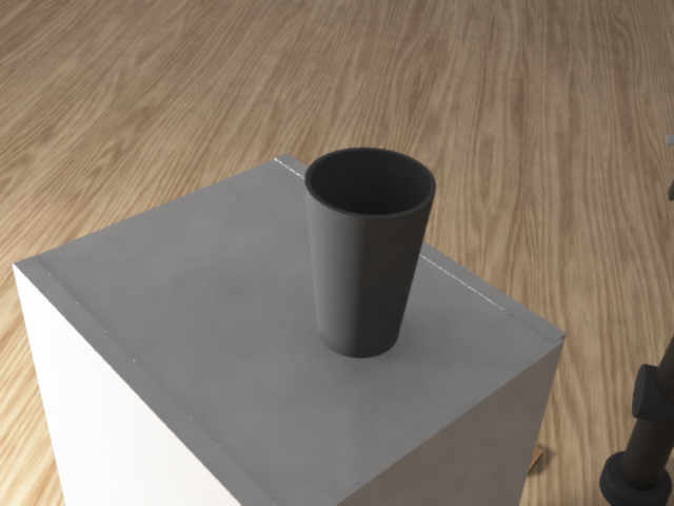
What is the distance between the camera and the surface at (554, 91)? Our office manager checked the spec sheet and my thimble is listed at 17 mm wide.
2123 mm
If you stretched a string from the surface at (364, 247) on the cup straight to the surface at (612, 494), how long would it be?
819 mm
